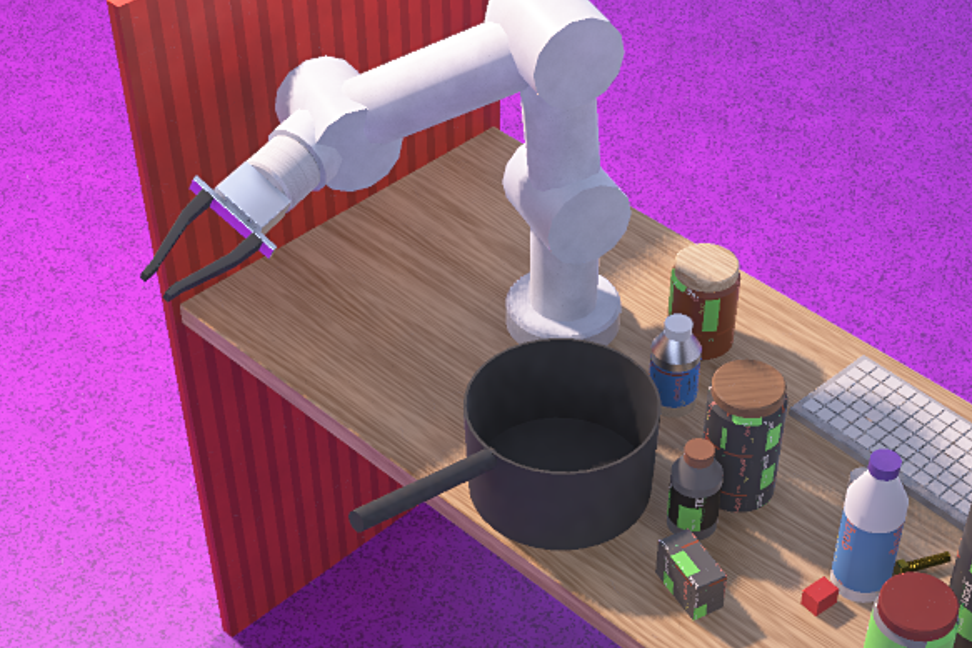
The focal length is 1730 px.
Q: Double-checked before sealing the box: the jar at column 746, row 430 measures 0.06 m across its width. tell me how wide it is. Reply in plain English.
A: For the jar at column 746, row 430, the width is 0.06 m.
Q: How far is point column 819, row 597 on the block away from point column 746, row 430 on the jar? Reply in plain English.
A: The distance from point column 819, row 597 on the block to point column 746, row 430 on the jar is 0.14 m.
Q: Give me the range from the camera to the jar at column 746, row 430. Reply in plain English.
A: The camera is separated from the jar at column 746, row 430 by 1.34 m.
